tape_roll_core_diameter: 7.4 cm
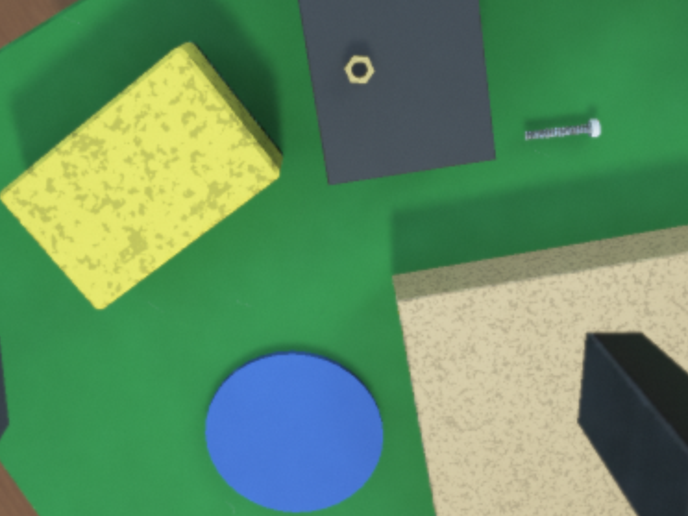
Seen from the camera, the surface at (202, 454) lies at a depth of 42.8 cm.
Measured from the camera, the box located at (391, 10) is 30.8 cm away.
